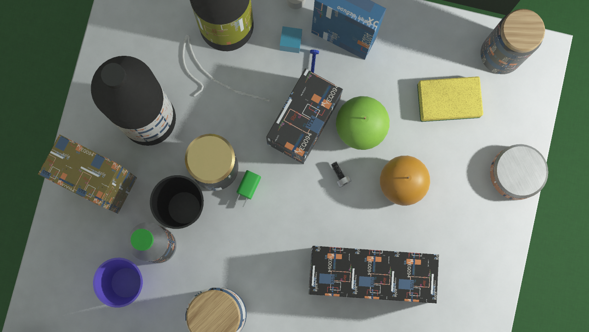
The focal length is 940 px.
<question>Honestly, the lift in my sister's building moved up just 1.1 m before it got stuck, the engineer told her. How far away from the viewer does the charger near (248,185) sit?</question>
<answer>That's 1.47 m.</answer>
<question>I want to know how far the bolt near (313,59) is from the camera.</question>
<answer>Estimated at 1.51 m.</answer>
